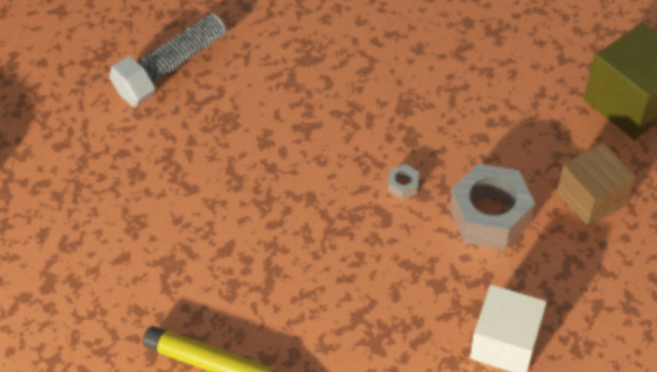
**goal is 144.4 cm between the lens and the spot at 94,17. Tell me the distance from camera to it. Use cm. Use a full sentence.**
The z-distance from the camera to the spot at 94,17 is 63.1 cm.

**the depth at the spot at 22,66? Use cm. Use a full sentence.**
The distance from the camera to the spot at 22,66 is 61 cm.

